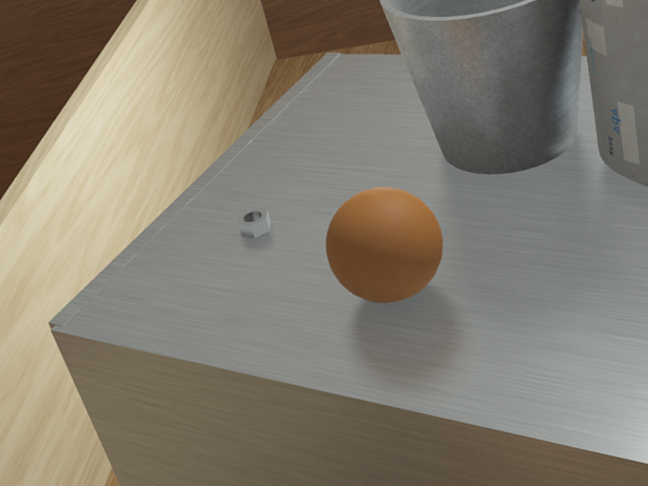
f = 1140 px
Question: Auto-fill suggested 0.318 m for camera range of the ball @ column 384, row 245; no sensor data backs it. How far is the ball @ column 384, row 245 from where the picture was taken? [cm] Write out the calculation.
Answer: Real size ≈ 4.2 cm
Edges: (342, 204), (425, 286)
Size in the image = √((425 − 342)² + (286 − 204)²) = 117 px
Distance = focal length × real size ÷ size in the image = 1140 × 4.2 ÷ 117 = 40.9 cm
